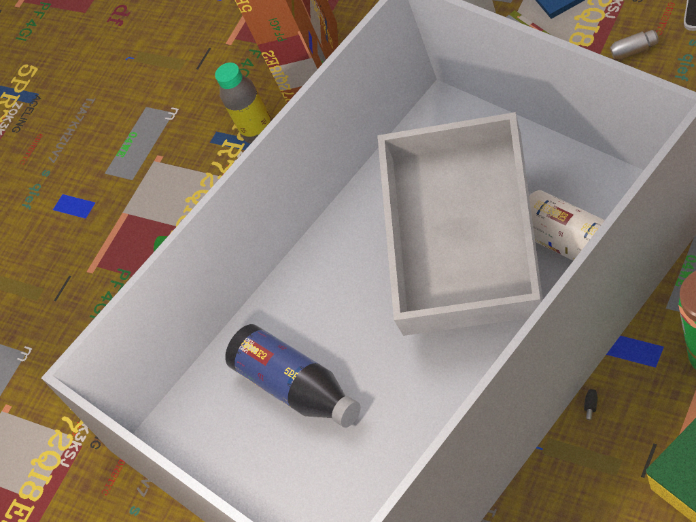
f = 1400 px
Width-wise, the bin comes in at 0.15 meters.
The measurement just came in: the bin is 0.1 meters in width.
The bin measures 0.1 meters across.
